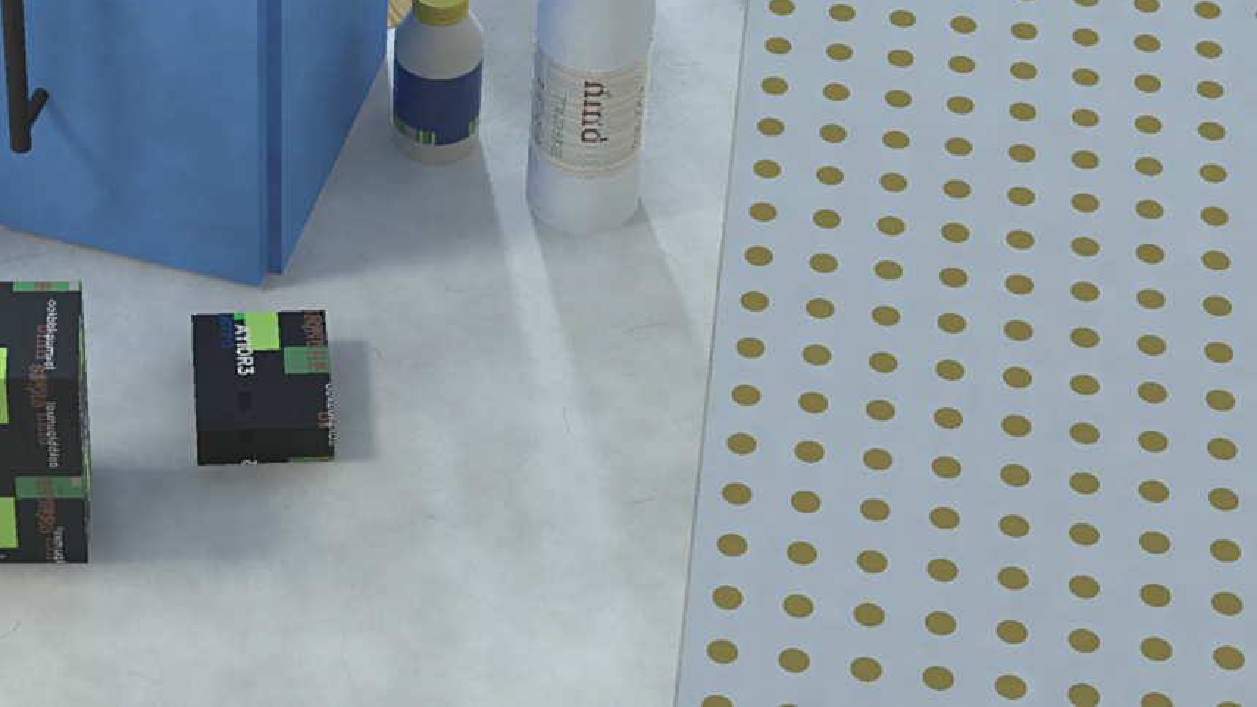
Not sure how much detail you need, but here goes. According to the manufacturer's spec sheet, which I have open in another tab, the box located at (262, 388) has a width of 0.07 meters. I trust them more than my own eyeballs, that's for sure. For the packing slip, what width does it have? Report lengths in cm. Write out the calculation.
Physical size ≈ 7.0 cm (as stated)
Answer: 7.0 cm
